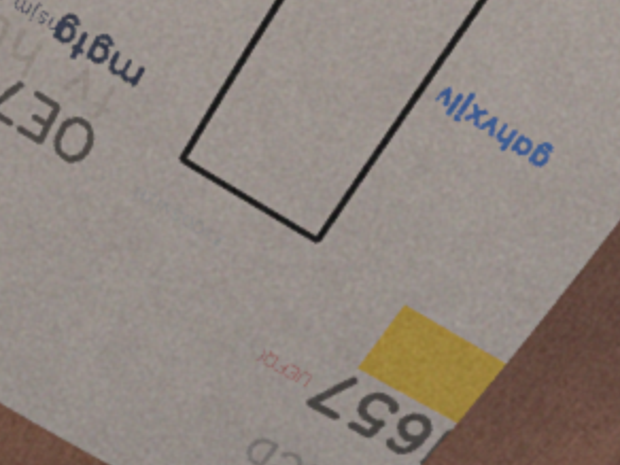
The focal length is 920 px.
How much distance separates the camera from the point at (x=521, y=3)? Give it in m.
0.192 metres
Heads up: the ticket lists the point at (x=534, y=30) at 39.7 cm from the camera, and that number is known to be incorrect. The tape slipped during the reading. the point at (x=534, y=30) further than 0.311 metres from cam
No
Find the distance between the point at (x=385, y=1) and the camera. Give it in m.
0.194 metres
